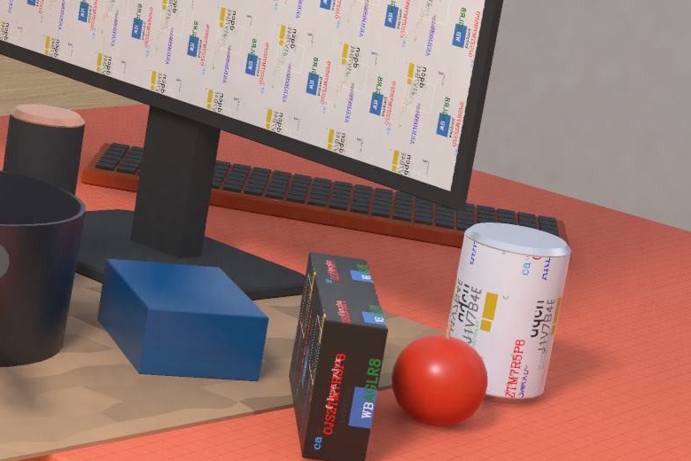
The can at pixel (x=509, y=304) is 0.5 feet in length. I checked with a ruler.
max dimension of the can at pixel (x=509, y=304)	0.5 feet
